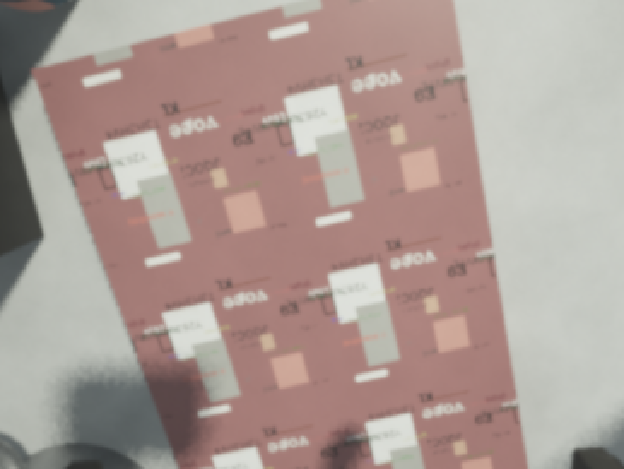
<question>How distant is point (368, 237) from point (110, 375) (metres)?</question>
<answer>0.148</answer>
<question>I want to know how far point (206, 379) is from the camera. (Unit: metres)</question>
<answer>0.243</answer>
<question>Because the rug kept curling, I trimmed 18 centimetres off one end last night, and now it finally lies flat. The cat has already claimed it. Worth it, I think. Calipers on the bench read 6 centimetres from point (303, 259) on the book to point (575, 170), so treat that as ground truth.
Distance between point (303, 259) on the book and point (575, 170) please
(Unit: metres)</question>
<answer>0.06</answer>
